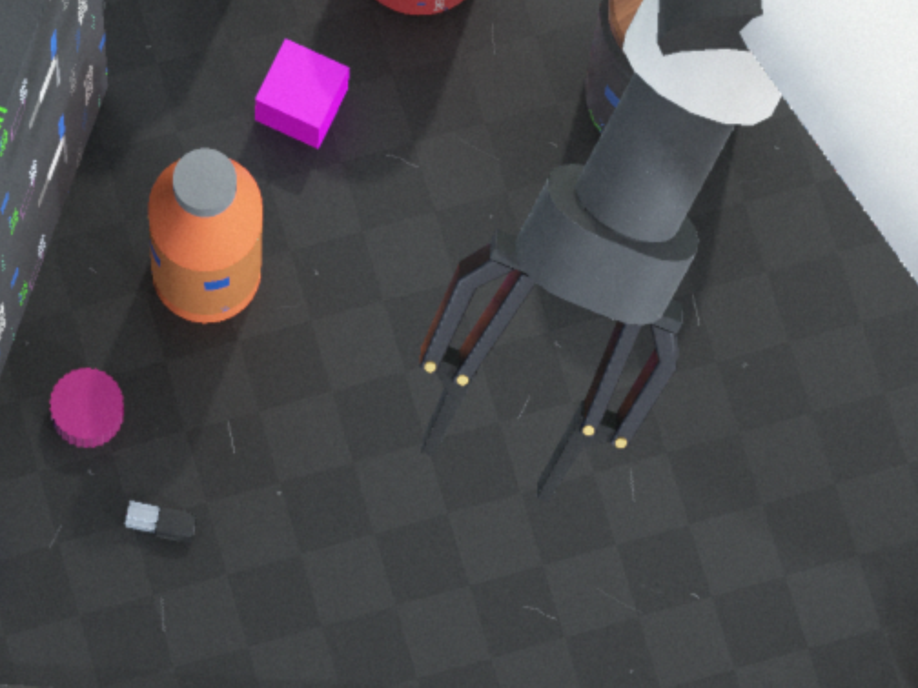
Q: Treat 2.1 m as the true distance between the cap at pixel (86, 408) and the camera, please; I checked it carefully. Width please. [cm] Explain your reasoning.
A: Depth = 210.0 cm (your figure)
Edges: (51, 407), (122, 407)
Apparent size = 122 − 51 = 71 px
Focal length ≈ 5600 px
Physical size = depth × apparent size ÷ focal length = 210.0 × 71 ÷ 5600 = 2.7 cm
